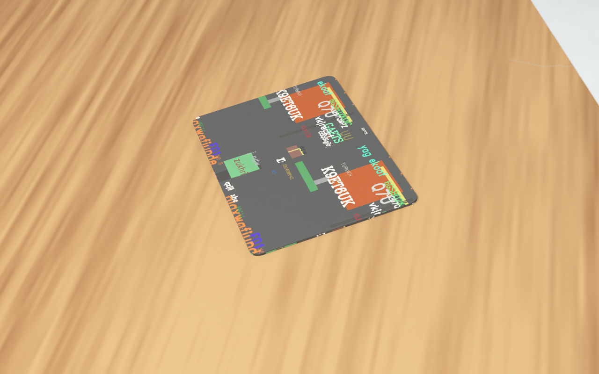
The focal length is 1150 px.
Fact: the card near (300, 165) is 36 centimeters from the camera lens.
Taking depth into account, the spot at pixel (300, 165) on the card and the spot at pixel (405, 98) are 5 centimeters apart.
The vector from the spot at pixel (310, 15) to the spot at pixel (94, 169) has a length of 11 centimeters.
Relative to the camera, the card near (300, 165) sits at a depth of 36 centimeters.
